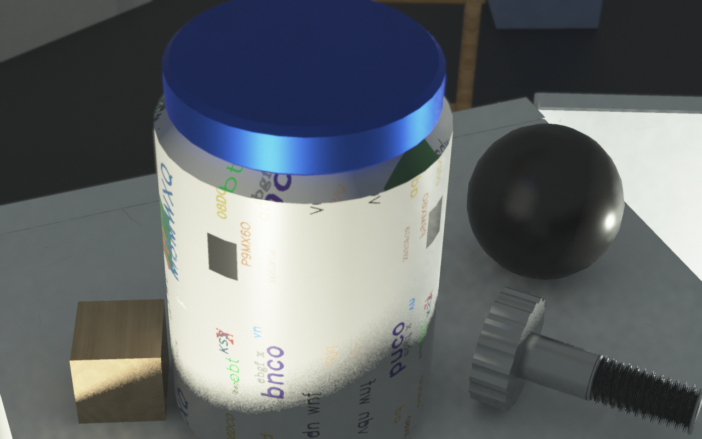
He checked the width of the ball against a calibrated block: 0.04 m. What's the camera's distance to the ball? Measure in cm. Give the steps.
Physical span ≈ 4.0 cm (as stated)
Edges: (466, 201), (623, 201)
Span in pixels = 623 - 466 = 157 px
Focal length ≈ 1270 px
Depth = focal length × physical span / span in pixels = 1270 × 4.0 / 157 = 32.4 cm
